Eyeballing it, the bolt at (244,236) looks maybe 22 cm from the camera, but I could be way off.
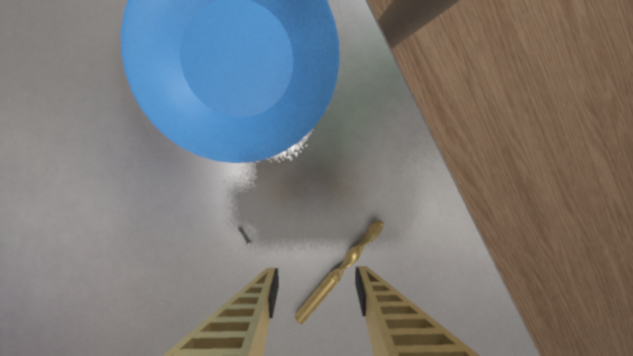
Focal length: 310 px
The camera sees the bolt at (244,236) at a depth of 25 cm.
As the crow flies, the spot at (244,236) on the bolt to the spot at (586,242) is 138 cm.
